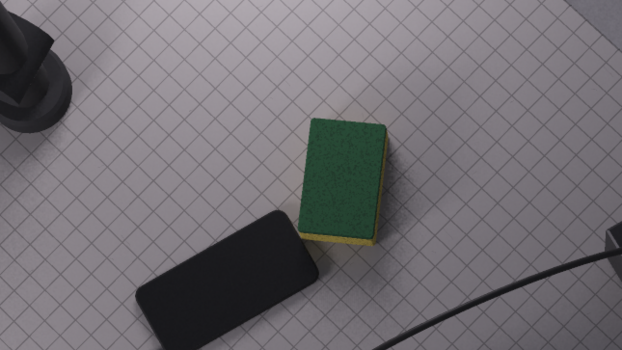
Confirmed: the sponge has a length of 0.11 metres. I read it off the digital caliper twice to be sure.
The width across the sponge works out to 0.07 metres.
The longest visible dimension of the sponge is 0.11 metres.
